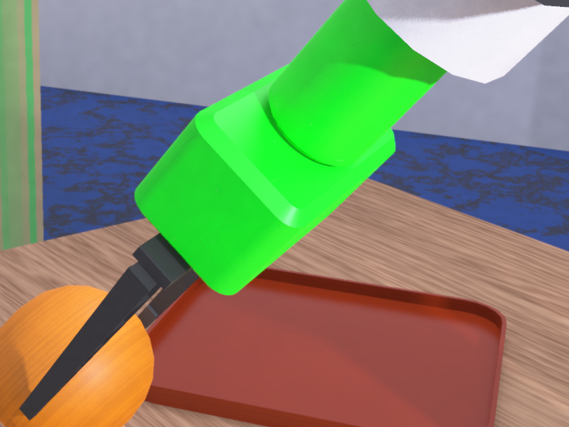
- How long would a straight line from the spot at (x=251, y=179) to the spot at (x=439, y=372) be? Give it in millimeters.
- 380mm
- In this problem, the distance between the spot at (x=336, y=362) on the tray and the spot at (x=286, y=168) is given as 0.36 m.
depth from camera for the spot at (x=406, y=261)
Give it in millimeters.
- 879mm
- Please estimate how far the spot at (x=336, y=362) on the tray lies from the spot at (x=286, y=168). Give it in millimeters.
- 360mm
